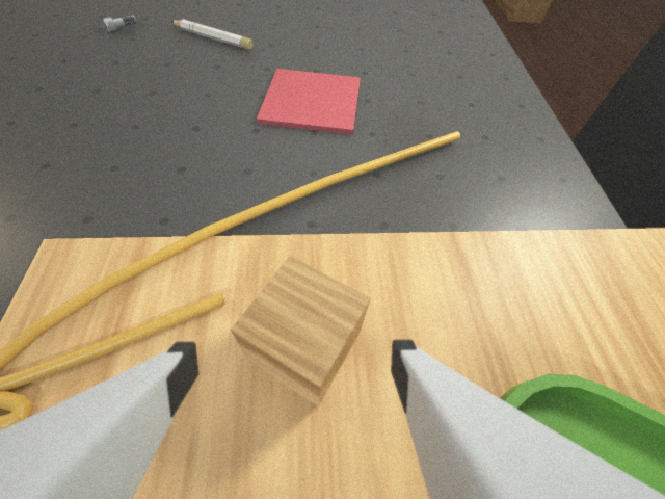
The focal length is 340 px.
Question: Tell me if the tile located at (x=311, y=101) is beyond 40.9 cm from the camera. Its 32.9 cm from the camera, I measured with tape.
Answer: Nope.

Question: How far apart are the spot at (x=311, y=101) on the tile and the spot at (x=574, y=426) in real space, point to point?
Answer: About 31.8 cm.

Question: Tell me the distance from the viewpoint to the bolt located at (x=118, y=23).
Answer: About 39.4 cm.

